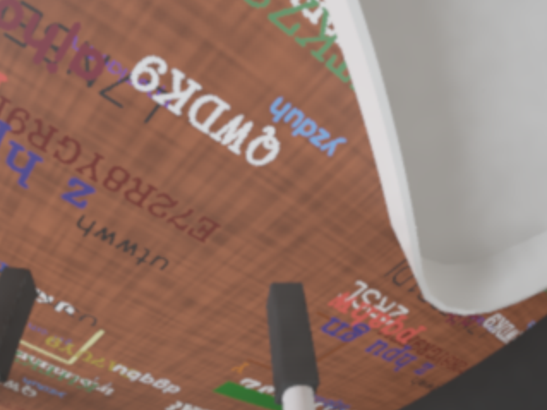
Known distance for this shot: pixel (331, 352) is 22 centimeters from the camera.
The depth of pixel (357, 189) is 15 centimeters.
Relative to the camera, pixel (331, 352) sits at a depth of 22 centimeters.
